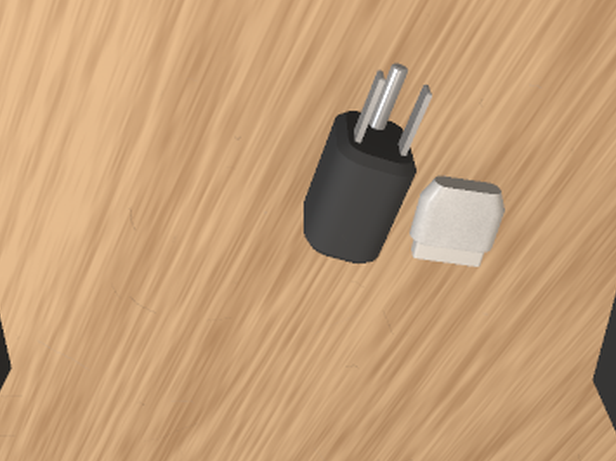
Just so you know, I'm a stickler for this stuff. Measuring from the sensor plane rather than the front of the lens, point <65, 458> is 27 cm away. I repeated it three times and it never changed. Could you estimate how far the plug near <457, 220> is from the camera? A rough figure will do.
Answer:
21 cm.
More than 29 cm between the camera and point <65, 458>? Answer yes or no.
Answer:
No.
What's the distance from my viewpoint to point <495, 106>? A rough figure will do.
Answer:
20 cm.
